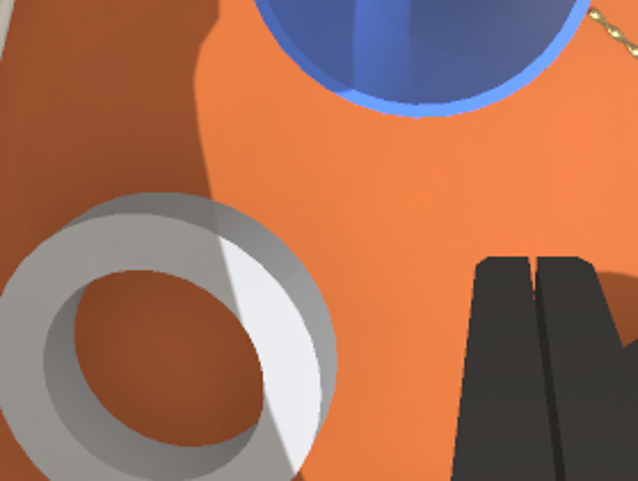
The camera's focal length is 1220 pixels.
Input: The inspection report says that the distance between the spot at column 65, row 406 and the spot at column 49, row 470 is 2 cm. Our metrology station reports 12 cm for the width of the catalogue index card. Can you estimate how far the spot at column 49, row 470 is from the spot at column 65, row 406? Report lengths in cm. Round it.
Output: 2 cm
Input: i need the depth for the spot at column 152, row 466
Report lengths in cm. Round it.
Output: ~38 cm
